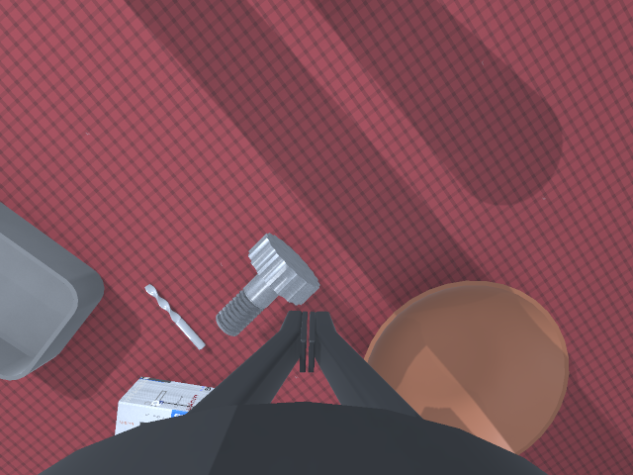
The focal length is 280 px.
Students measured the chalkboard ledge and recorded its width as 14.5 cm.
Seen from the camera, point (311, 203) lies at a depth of 19.7 cm.
